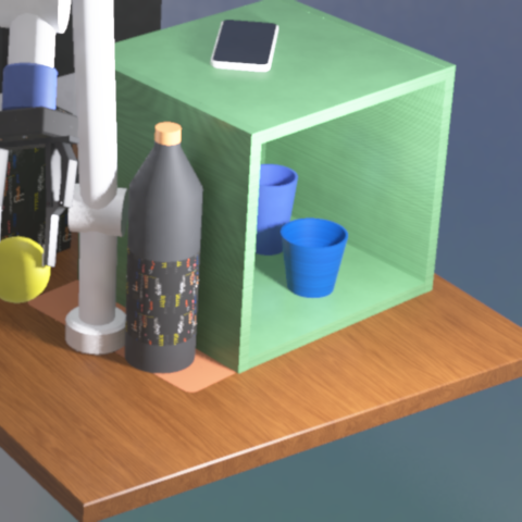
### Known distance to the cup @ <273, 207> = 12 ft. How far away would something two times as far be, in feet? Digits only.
24

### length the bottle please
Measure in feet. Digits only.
1.4

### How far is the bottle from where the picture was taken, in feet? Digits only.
10.7

